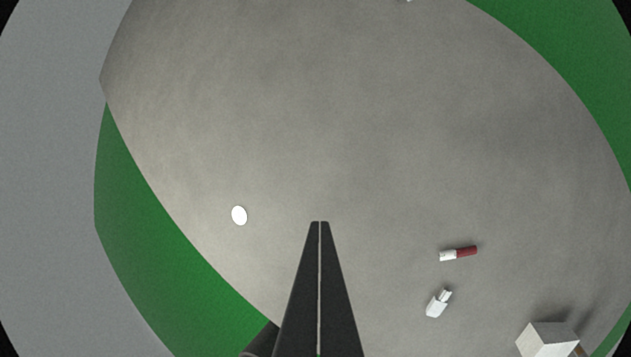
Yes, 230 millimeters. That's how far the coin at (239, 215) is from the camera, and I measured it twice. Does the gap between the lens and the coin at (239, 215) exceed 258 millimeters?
nope
